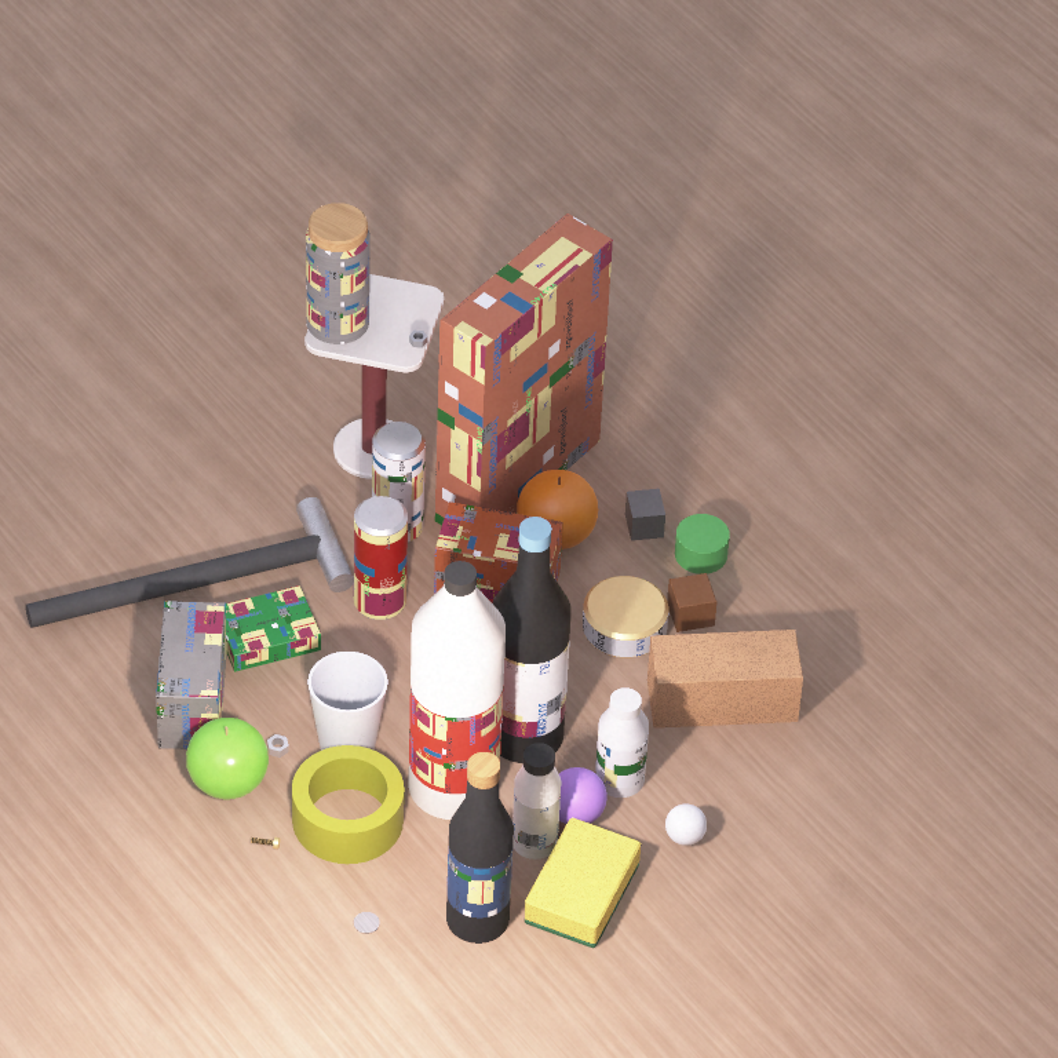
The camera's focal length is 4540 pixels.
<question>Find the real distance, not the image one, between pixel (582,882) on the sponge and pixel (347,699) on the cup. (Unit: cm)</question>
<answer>31 centimetres.</answer>
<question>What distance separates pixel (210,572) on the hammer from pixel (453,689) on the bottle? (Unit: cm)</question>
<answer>42 centimetres.</answer>
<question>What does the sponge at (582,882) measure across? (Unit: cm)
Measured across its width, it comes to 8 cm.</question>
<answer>8 centimetres.</answer>
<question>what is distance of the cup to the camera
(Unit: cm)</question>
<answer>446 centimetres.</answer>
